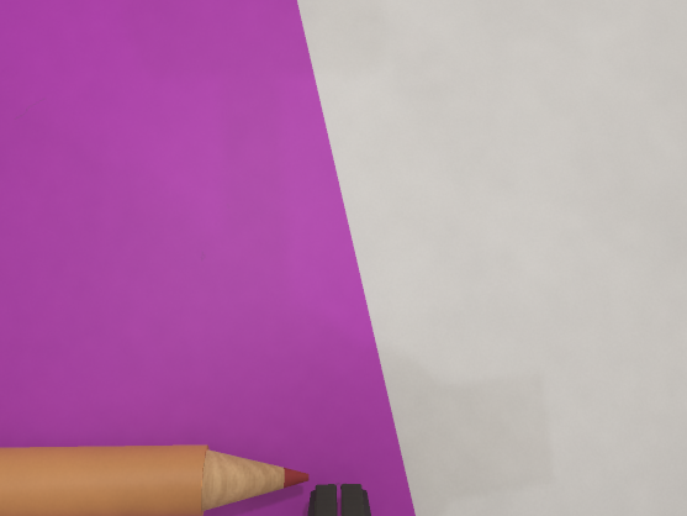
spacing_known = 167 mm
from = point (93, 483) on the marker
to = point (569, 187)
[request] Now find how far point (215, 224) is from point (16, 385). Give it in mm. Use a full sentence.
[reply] Between point (16, 385) and point (215, 224), the distance is 67 mm.
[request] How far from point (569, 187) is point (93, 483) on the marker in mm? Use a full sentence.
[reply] The direct distance between point (93, 483) on the marker and point (569, 187) works out to 167 mm.
